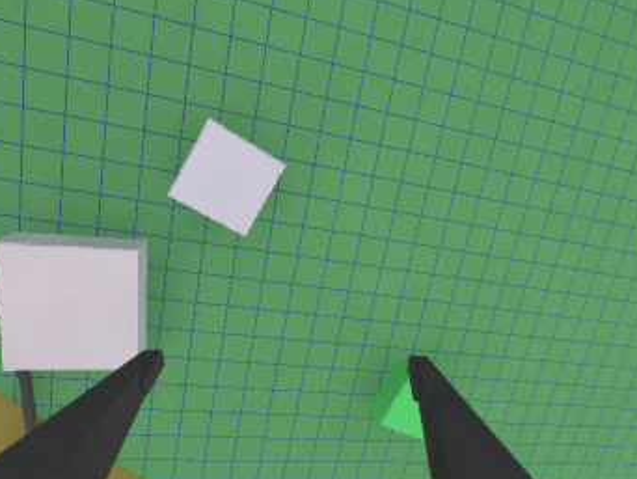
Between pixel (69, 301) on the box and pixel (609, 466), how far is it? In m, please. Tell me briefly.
Around 0.397m.
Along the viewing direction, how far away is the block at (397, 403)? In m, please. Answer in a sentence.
The depth is 0.241m.
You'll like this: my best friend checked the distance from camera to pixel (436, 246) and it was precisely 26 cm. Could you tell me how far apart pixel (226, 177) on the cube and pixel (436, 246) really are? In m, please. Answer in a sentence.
I get 0.138m.
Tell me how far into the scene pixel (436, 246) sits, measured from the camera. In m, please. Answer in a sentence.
That's given as 0.26m.
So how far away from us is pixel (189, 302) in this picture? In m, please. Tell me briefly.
Depth: 0.238m.
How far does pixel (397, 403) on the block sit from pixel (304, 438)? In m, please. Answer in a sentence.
I get 0.068m.
